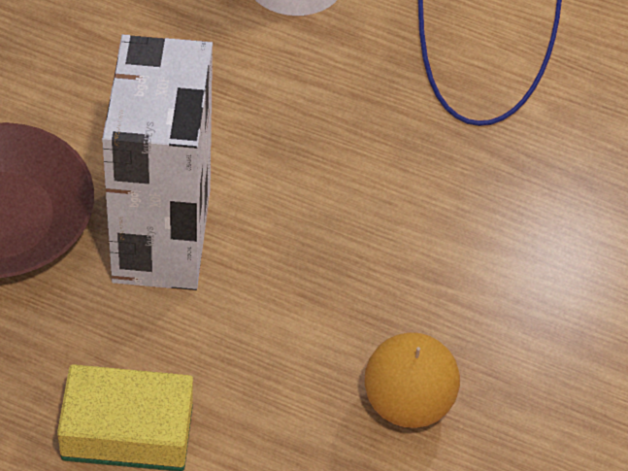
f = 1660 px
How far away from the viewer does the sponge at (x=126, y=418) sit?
Roughly 111.2 cm.
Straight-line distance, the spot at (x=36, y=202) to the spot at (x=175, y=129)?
Around 20.7 cm, point to point.
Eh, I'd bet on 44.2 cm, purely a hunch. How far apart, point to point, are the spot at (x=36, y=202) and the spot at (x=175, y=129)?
It's about 20.7 cm.
